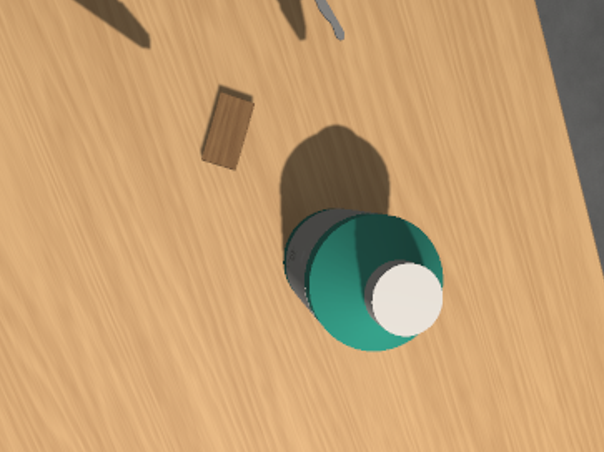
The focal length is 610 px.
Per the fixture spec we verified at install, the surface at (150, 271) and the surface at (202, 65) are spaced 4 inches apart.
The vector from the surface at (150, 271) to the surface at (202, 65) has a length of 4 inches.
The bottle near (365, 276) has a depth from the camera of 8 inches.
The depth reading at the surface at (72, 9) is 12 inches.
